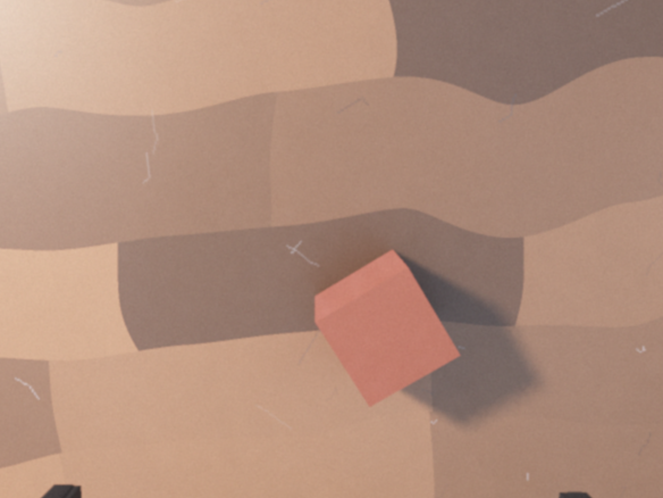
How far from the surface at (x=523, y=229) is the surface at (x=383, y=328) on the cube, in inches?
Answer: 3.3
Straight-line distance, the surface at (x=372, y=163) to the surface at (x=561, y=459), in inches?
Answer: 6.6
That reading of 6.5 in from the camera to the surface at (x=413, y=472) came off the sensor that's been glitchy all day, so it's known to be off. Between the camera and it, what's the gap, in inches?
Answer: 10
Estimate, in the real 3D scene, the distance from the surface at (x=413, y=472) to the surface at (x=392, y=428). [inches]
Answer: 1
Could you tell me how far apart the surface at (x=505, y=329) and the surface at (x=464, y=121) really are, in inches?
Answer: 3.7
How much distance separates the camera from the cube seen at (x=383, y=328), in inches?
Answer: 7.9
